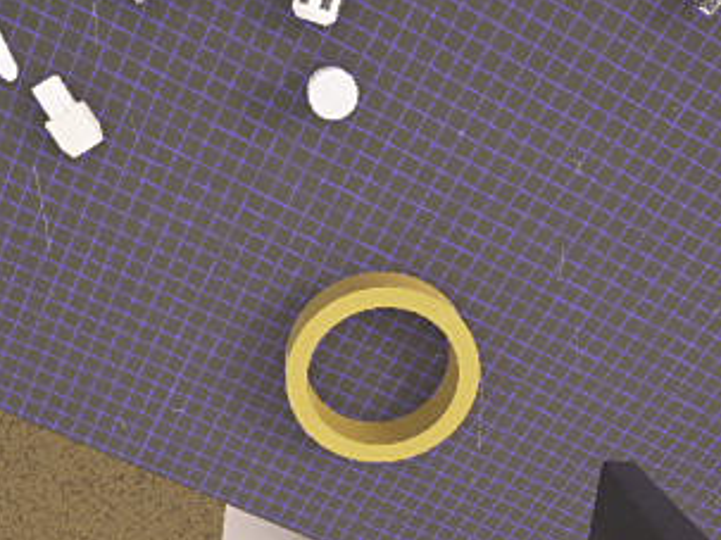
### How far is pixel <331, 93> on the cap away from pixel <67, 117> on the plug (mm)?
Approximately 119 mm.

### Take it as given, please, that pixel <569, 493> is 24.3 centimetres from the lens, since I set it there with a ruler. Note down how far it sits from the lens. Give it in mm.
243 mm.

